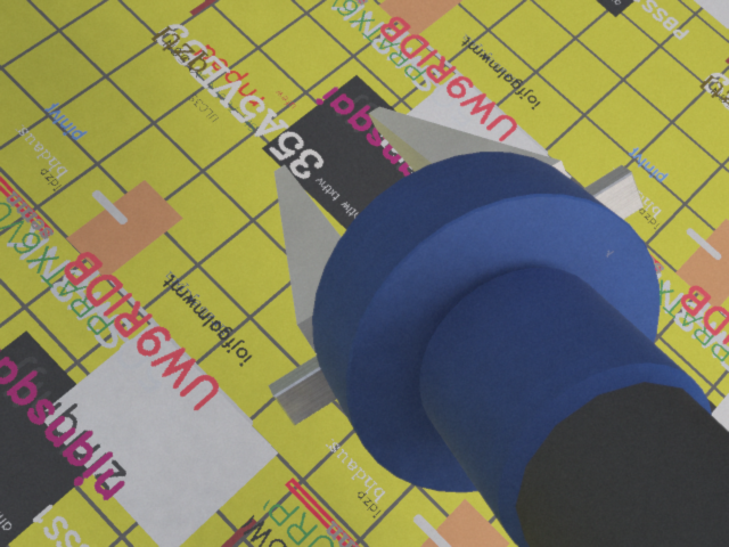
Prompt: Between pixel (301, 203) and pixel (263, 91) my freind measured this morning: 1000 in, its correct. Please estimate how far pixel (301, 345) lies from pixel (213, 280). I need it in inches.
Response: Roughly 2 in

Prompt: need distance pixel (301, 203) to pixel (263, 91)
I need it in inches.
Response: Roughly 8.6 in. The 1000 in figure must have the wrong number or unit.

